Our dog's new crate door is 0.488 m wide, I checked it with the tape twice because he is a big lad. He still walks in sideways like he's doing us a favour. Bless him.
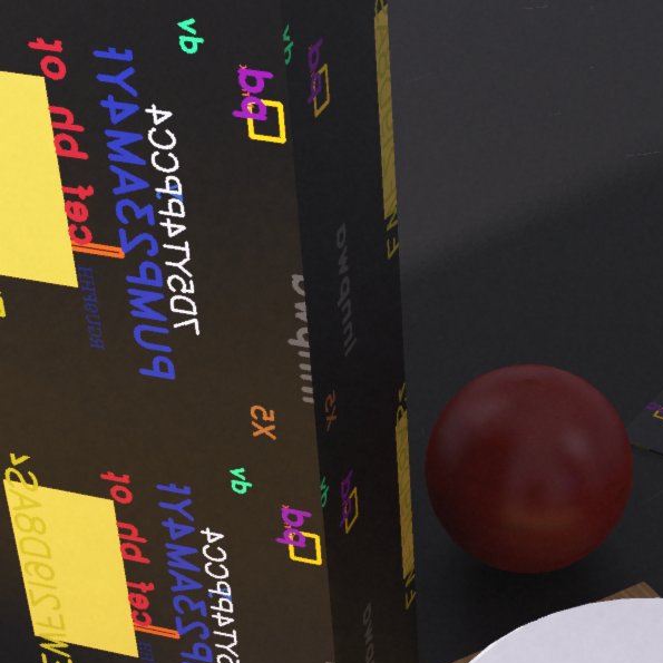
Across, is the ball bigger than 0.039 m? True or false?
true
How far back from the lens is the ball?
That's 0.497 m.
